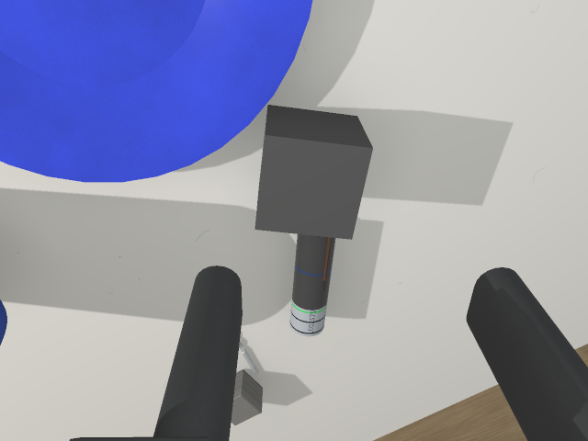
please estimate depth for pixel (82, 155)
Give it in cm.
22.3
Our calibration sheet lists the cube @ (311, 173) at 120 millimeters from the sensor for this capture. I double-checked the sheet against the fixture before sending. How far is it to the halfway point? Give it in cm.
6
